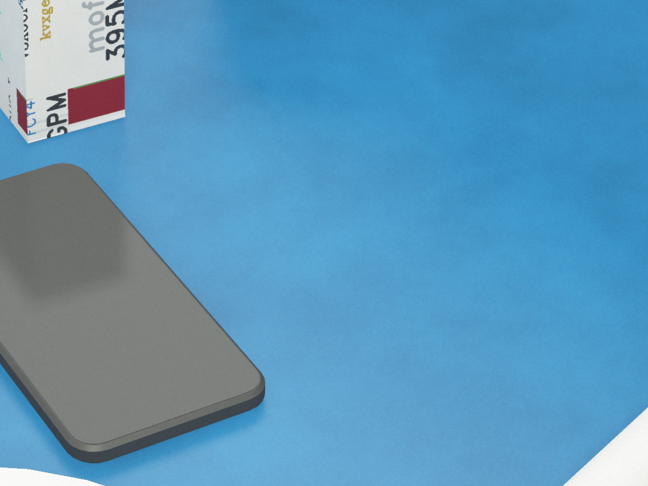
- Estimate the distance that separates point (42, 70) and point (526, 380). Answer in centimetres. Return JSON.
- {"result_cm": 22.8}
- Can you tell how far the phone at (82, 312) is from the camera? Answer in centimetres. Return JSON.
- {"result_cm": 90}
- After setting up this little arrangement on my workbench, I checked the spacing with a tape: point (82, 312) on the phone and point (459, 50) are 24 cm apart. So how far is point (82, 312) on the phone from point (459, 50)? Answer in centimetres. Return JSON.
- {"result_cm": 24}
